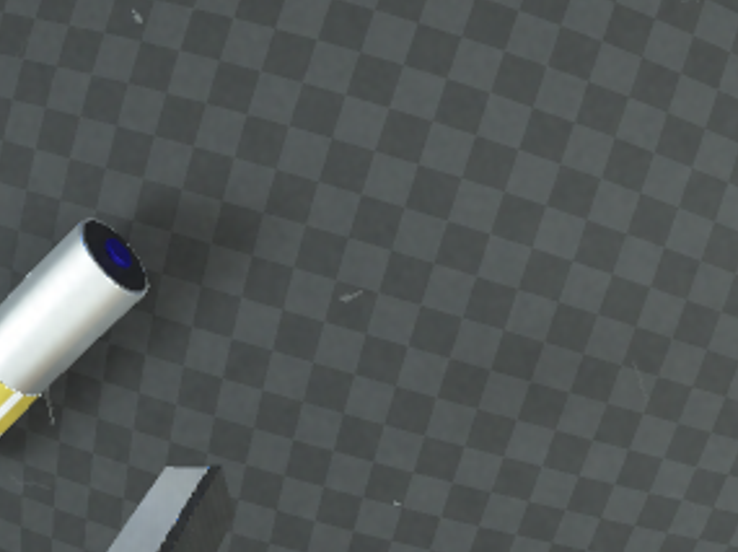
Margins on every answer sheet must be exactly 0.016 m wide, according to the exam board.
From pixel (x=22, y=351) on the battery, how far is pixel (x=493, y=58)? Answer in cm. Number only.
10.1
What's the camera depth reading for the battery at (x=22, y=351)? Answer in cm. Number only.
12.4
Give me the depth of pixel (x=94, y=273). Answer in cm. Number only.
12.1
